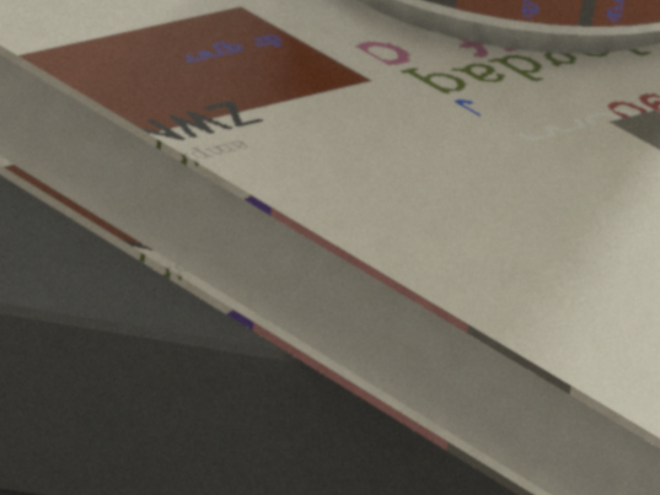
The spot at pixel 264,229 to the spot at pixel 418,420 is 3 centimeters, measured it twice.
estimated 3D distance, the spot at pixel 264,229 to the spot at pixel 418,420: 3 centimeters
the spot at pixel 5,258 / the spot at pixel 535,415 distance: 7 centimeters
